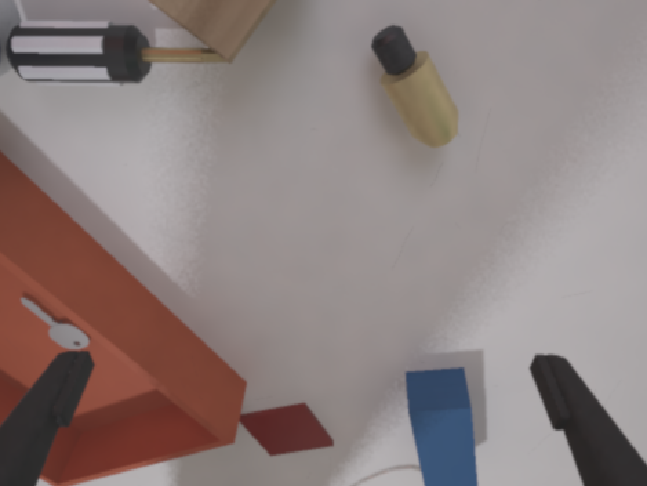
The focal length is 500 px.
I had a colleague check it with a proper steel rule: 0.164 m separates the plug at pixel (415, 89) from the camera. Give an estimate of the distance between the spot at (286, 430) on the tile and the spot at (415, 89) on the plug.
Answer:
about 0.251 m
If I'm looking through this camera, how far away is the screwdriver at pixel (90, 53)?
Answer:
about 0.162 m
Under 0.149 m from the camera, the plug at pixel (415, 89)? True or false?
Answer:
false
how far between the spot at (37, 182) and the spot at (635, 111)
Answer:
about 0.249 m
